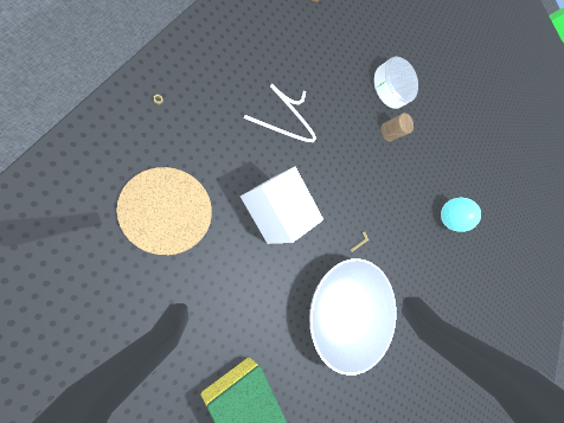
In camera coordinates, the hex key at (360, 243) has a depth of 18.6 inches.
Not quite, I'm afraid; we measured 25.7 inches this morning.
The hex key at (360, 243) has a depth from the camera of 25.7 inches.
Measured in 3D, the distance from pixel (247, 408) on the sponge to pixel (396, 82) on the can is 29.7 inches.
